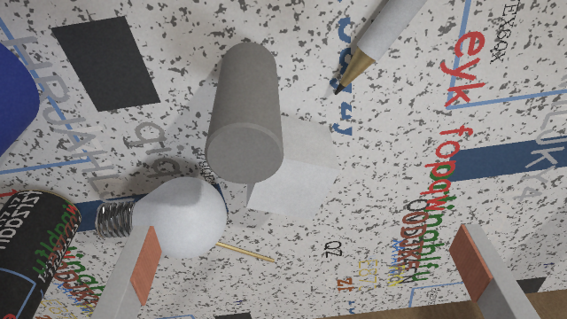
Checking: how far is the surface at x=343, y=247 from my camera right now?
about 33.8 centimetres
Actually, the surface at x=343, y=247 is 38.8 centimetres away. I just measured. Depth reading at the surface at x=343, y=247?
38.8 centimetres
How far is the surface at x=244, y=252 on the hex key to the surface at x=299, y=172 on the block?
about 17.4 centimetres
